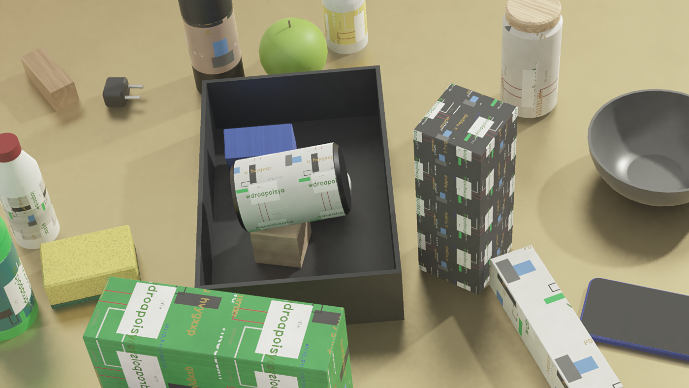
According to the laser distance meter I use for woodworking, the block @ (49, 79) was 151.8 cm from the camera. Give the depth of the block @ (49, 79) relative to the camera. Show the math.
Depth ≈ 151.8 cm (your figure)
There's nothing to calculate: the depth is 151.8 cm.
